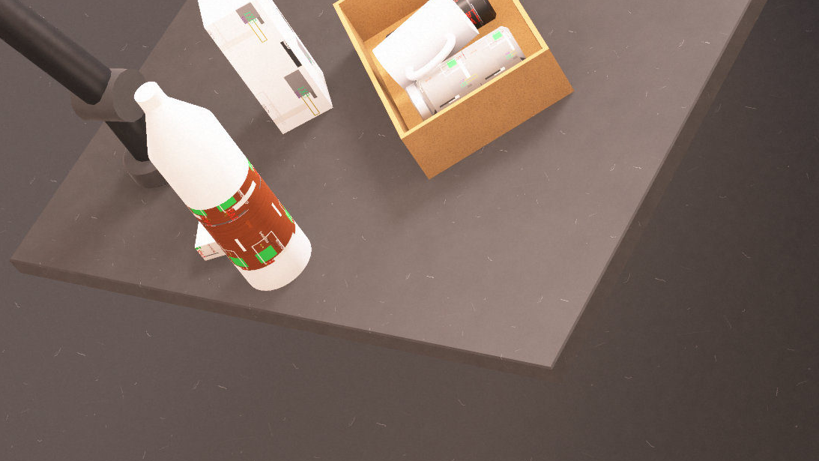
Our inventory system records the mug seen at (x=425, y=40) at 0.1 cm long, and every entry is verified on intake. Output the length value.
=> 0.1 cm can't be right. It looks like about 0.1 m.
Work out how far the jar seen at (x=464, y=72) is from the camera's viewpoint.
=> 2.7 m
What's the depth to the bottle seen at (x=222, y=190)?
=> 2.6 m
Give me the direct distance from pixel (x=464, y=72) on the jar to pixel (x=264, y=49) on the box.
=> 0.3 m
